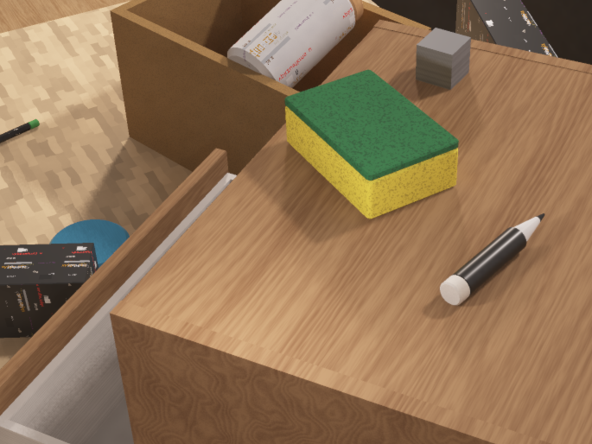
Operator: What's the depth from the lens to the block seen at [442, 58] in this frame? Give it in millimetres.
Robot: 891 millimetres.
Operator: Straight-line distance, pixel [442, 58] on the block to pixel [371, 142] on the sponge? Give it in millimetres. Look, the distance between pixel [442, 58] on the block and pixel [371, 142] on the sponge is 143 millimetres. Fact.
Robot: 143 millimetres.
